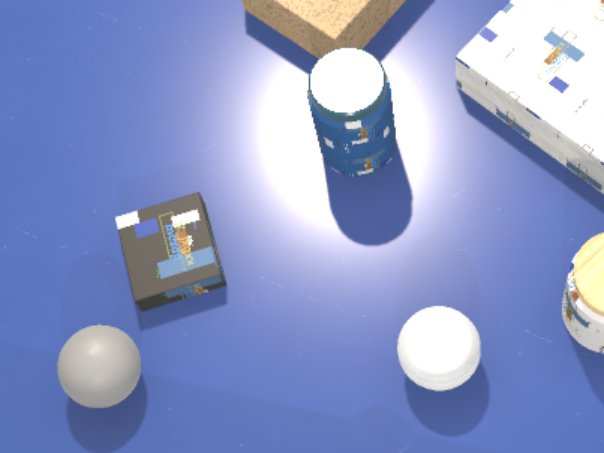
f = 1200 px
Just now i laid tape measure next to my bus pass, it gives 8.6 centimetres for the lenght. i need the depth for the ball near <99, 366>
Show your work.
Physical span ~ 6.4 cm
Edge pixels: (70, 396), (128, 337)
Apparent span = sqrt((128 - 70)**2 + (396 - 337)**2) = 83 px
Distance from the camera = focal length * physical span / apparent span = 1200 * 6.4 / 83 = 92.5 cm
